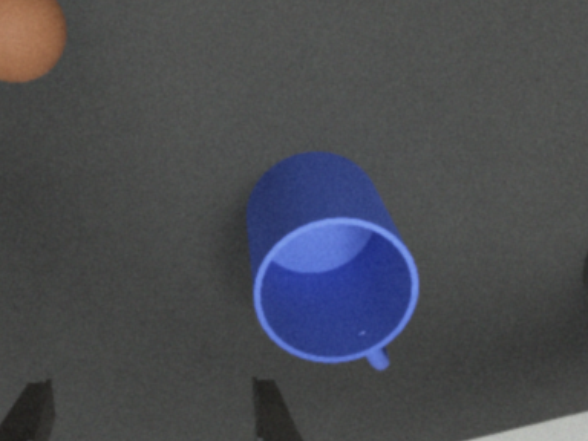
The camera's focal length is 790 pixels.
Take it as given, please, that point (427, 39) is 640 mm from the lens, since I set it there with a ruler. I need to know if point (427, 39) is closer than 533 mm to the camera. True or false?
False
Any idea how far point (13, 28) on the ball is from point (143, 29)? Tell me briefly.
A string stretched from point (13, 28) on the ball to point (143, 29) would measure 113 mm.
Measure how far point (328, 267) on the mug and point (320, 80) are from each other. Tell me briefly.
The Euclidean distance from point (328, 267) on the mug to point (320, 80) measures 167 mm.
